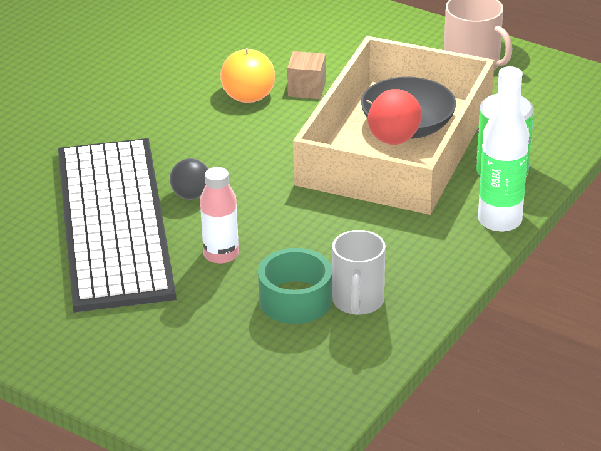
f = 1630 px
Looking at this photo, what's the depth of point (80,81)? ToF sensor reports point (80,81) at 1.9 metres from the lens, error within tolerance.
1.9 metres
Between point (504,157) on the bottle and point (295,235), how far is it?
roughly 0.23 metres
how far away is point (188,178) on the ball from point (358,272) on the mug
roughly 0.25 metres
